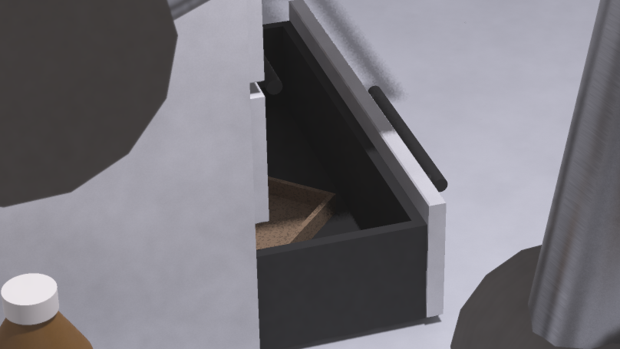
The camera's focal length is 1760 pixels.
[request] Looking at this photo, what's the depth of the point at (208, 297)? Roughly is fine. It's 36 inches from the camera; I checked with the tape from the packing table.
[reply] 36 inches
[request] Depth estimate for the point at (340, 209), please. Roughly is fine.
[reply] 42 inches
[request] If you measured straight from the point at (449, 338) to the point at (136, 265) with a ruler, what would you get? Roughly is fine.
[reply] 7 inches
